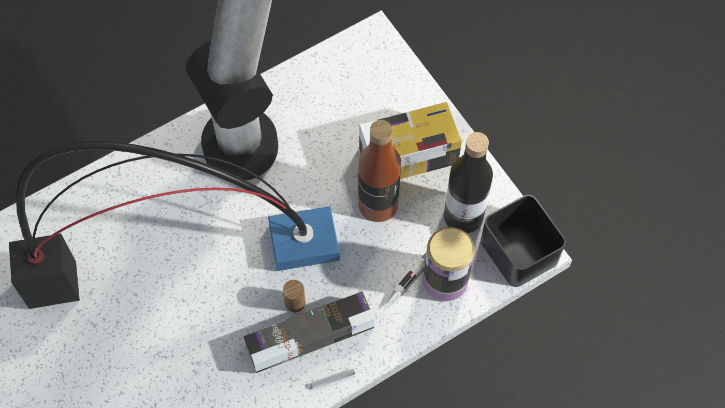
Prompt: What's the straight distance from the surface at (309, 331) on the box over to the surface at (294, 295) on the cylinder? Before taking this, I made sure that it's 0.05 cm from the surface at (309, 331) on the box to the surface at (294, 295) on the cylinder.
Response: Roughly 0.05 m. The 0.05 cm figure must have the wrong number or unit.

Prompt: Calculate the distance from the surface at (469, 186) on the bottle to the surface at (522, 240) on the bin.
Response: 0.17 m.

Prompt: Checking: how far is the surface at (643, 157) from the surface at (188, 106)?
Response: 1.01 m.

